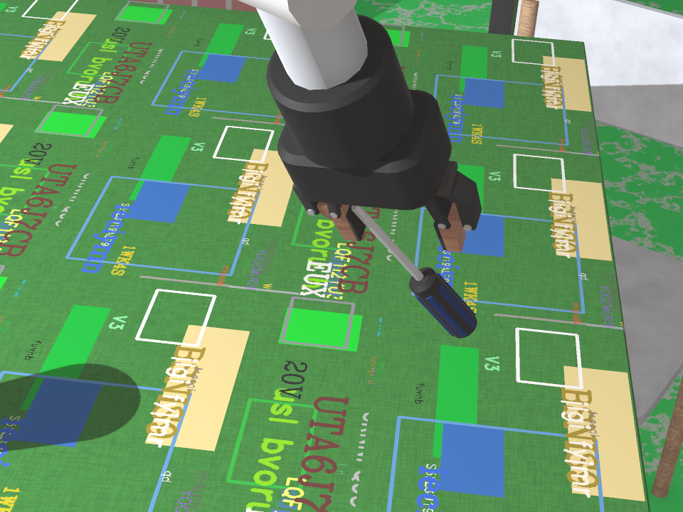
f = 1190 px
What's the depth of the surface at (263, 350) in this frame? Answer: I'd say 38.2in.
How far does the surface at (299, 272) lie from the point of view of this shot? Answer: Looks like 42in.
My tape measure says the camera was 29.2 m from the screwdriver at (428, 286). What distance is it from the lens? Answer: Roughly 29.2in. The 29.2 m figure must have the wrong number or unit.
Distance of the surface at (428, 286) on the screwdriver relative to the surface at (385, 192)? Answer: roughly 5.3in
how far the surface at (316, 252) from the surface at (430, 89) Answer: 15in or so.
